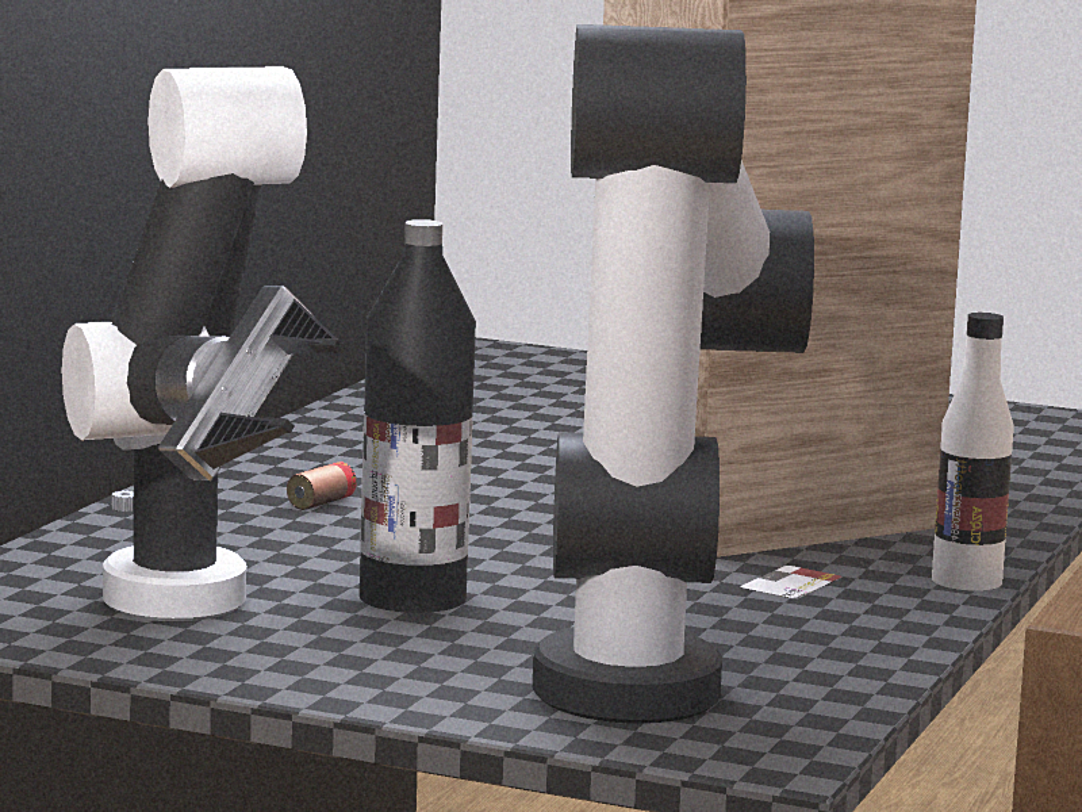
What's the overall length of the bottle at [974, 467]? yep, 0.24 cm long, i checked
It looks closer to 0.24 m, so I'd double-check that 0.24 cm.
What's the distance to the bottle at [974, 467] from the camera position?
2.68 m
